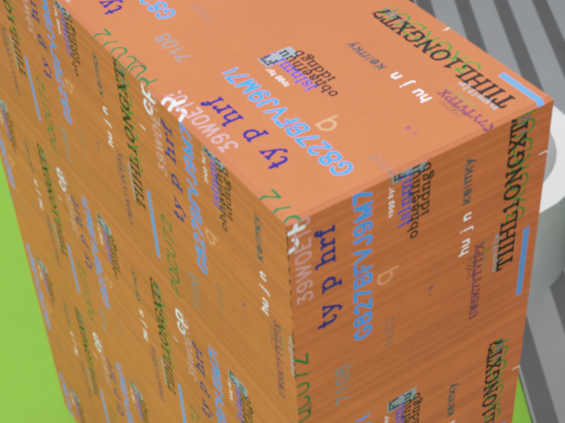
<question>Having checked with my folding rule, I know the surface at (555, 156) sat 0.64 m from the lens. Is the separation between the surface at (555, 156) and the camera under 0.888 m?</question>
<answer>yes</answer>
